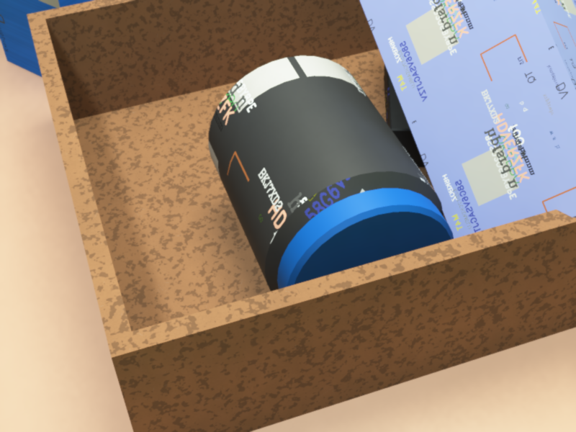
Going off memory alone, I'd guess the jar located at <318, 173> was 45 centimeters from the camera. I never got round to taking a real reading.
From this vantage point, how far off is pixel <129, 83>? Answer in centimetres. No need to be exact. 54
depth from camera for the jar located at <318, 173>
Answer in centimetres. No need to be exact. 37
